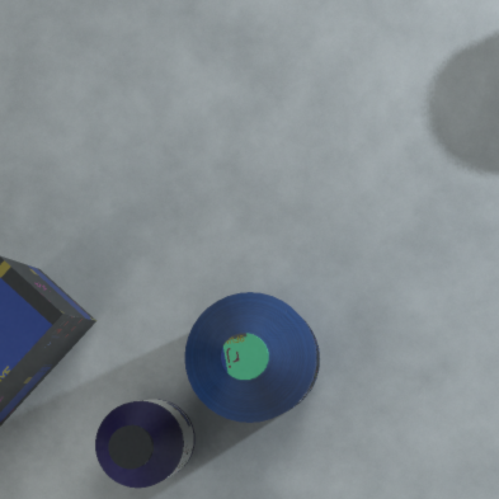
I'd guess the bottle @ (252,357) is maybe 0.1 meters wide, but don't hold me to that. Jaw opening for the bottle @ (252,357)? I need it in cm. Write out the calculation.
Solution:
Distance ≈ 154.9 cm
Edge pixels: (203, 311), (296, 404)
Apparent span = √((296 - 203)² + (404 - 311)²) = 132 px
Focal length ≈ 2310 px
Actual span = distance · apparent span / focal length = 154.9 · 132 / 2310 = 8.9 cm
